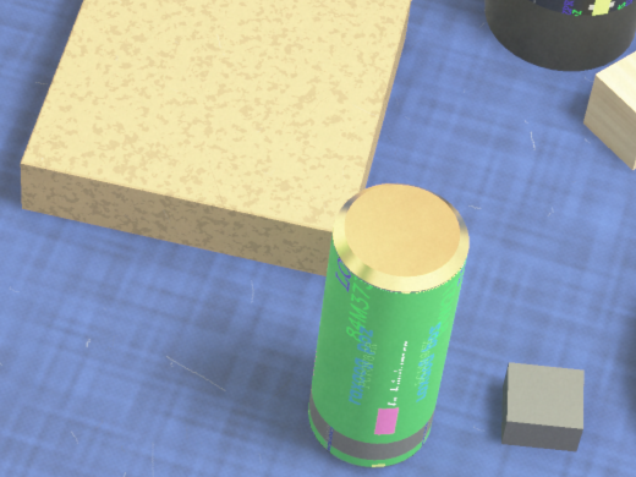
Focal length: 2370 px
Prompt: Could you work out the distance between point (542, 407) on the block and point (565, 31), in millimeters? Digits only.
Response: 210

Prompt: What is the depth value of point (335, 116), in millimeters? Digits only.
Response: 1078

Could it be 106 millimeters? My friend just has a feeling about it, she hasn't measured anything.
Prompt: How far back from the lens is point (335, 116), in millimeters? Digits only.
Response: 1078

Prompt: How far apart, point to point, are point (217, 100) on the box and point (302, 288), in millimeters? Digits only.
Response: 95

